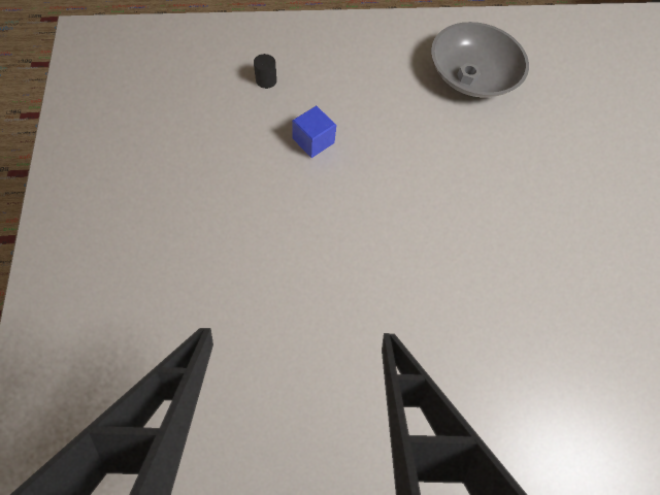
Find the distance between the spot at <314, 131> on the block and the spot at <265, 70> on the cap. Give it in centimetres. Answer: 8 cm
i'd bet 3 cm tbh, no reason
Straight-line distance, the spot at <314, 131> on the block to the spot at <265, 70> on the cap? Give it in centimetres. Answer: 8 cm
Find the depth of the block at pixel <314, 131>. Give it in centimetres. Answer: 32 cm
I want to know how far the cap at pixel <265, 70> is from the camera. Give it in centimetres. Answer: 35 cm
